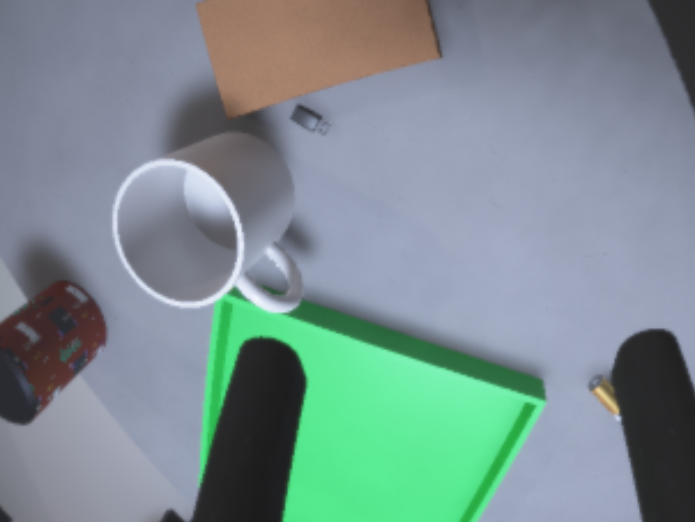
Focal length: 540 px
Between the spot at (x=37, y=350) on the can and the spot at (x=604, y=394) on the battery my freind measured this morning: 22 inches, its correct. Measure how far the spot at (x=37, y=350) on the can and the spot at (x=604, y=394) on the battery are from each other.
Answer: 22 inches
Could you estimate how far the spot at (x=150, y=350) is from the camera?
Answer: 23.4 inches
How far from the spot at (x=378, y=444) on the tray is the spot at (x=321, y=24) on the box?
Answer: 16.6 inches
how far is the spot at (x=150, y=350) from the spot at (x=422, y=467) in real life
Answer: 13.2 inches
